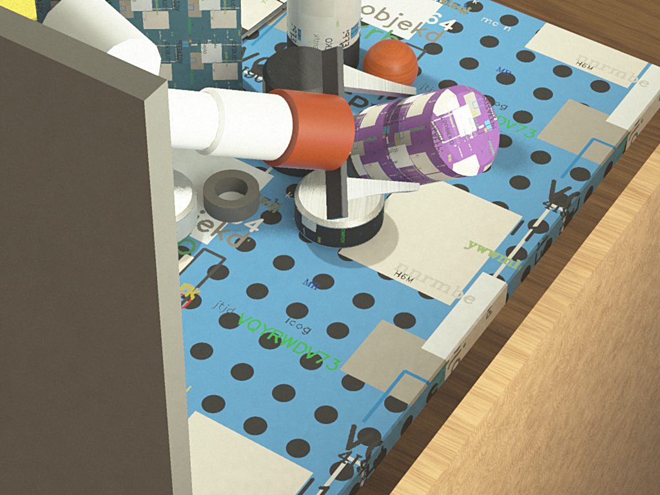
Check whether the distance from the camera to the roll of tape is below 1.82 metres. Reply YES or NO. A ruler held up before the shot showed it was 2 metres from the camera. NO
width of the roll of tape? 0.06 metres
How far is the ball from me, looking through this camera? 2.13 metres
